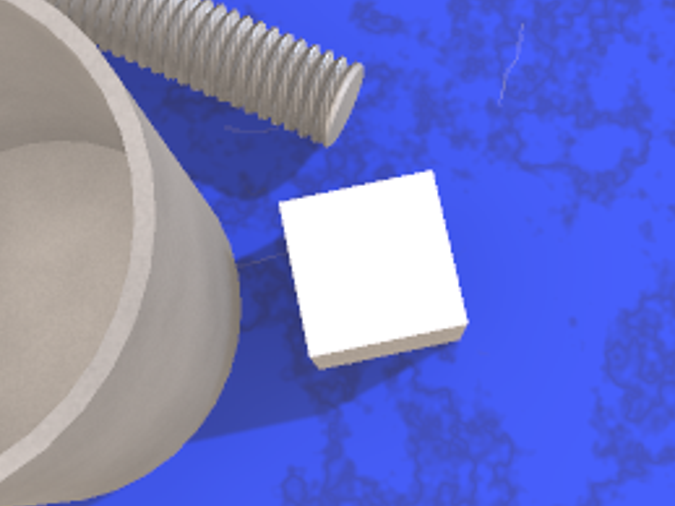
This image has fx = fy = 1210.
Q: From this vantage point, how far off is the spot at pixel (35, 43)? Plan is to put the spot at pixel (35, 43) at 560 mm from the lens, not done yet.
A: 195 mm
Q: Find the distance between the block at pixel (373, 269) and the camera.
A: 234 mm
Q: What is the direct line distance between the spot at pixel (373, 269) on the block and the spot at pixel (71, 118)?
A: 71 mm
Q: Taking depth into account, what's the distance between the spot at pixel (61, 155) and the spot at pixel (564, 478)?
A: 130 mm
